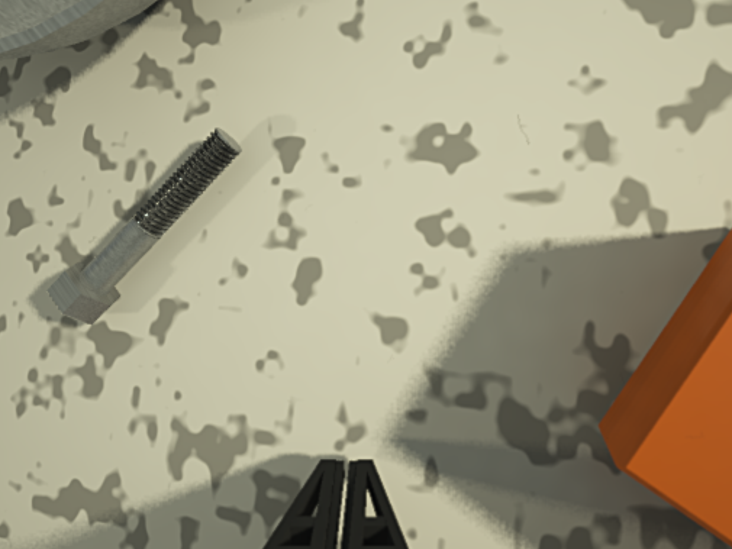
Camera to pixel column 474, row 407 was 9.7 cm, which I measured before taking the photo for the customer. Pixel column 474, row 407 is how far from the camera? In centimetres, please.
9.7
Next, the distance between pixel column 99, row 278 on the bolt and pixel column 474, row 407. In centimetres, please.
7.6
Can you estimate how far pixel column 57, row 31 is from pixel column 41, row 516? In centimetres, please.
9.7
